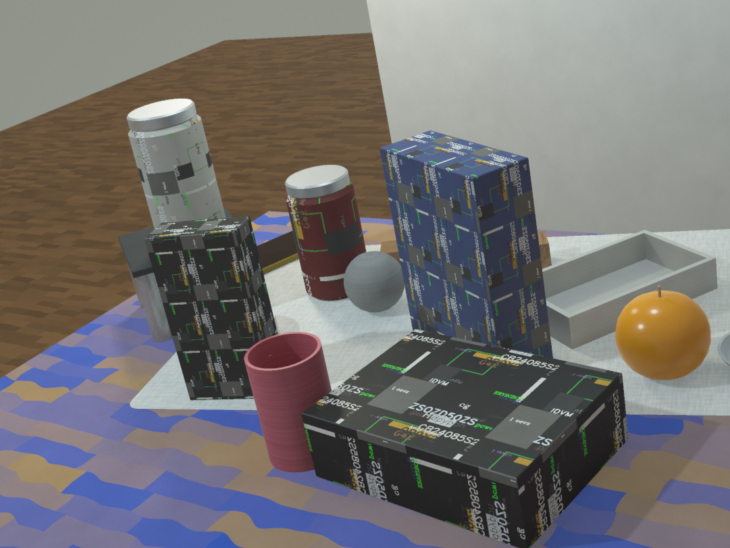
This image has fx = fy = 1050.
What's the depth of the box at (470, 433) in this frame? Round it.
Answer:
78 cm.
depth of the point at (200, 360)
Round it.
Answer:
102 cm.
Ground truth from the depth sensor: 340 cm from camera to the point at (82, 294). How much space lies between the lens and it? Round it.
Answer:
340 cm.
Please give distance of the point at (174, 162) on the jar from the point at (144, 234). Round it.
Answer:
15 cm.
